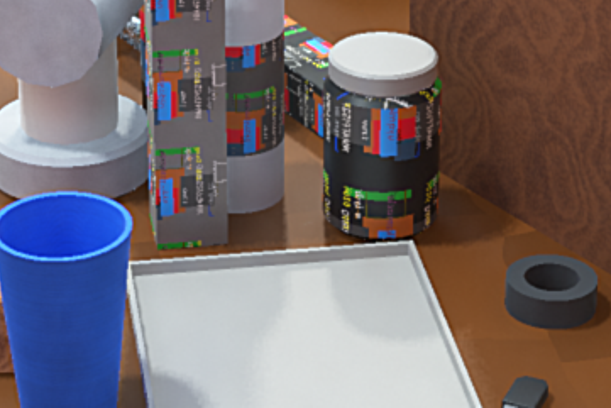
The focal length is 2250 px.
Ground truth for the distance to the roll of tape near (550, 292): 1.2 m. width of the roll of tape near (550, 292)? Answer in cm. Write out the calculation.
Distance from the camera ≈ 120.0 cm (your figure)
Endpoints: (505, 292), (596, 292)
Size in the image = 596 - 505 = 91 px
True size = distance from the camera × size in the image / focal length = 120.0 × 91 / 2250 = 4.9 cm
